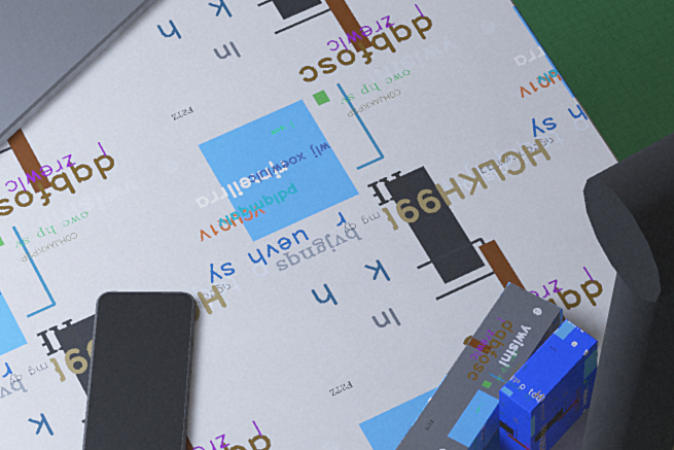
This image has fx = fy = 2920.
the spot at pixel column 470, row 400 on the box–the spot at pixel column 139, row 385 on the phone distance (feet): 0.8
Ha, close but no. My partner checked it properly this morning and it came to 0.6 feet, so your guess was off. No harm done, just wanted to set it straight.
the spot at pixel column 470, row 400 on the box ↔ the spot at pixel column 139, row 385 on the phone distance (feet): 0.6
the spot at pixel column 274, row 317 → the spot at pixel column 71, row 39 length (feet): 0.7
